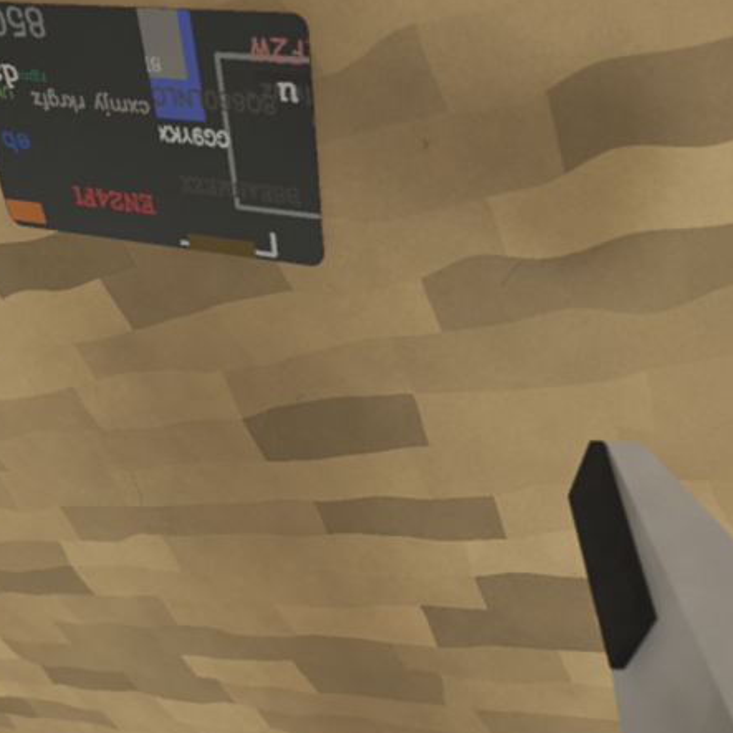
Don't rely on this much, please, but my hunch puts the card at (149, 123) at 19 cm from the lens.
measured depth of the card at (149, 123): 17 cm
